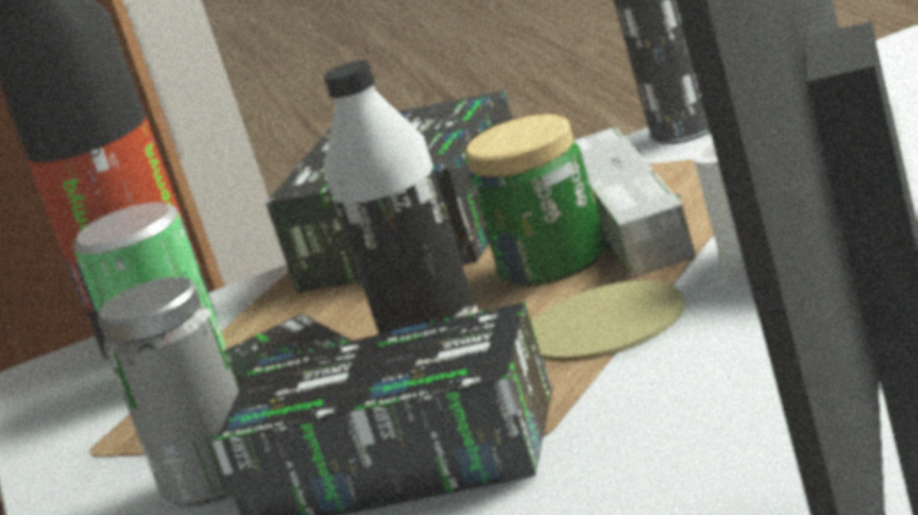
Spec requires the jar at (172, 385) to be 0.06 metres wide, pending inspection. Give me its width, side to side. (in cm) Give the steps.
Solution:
Distance from the camera ≈ 133.5 cm
Edge pixels: (129, 411), (230, 373)
Size in pixels = sqrt((230 - 129)^2 + (411 - 373)^2) = 108 px
Focal length ≈ 2280 px
True size = distance from the camera * size in pixels / focal length = 133.5 * 108 / 2280 = 6.3 cm
